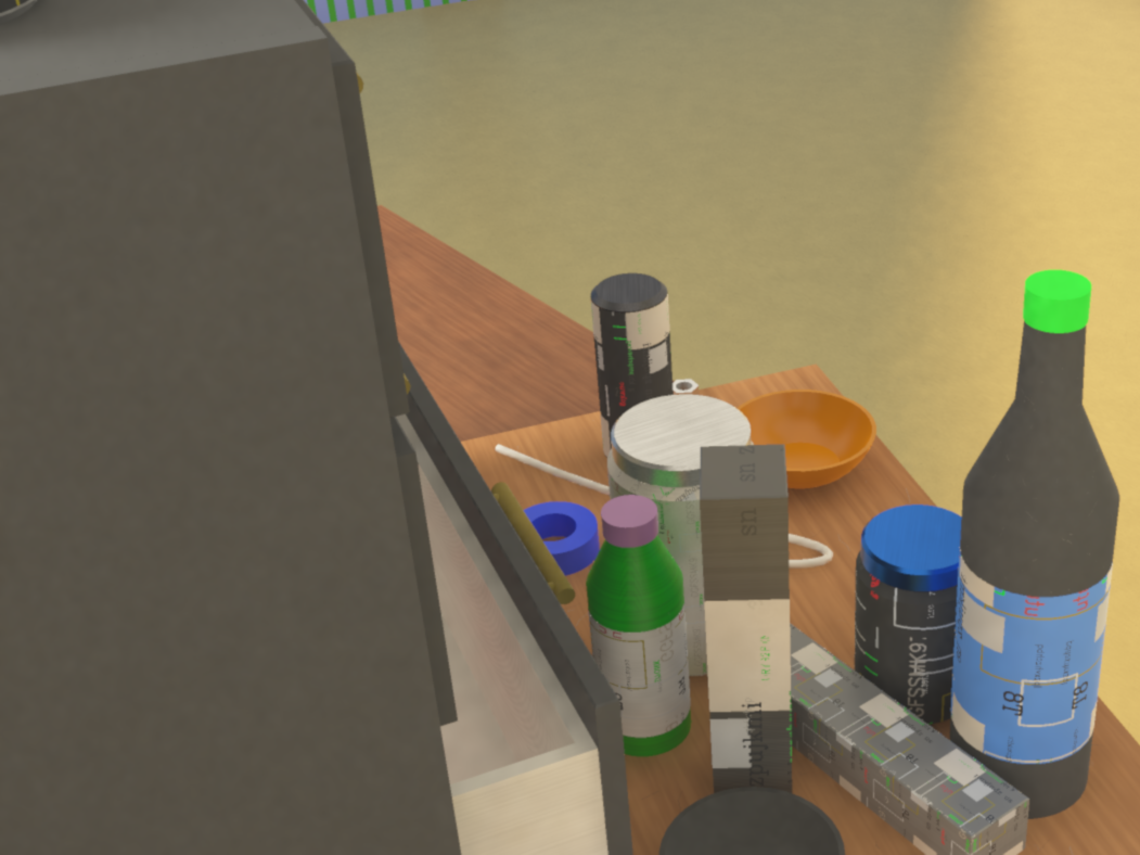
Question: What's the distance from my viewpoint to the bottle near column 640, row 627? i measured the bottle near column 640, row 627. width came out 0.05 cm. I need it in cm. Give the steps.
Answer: 0.05 cm can't be right, so I'll go by the picture.
Real span ≈ 5.2 cm
Endpoints: (590, 629), (685, 622)
Apparent span = √((685 - 590)² + (629 - 622)²) = 95 px
Focal length ≈ 1660 px
Depth = focal length · real span / apparent span = 1660 · 5.2 / 95 = 90.9 cm
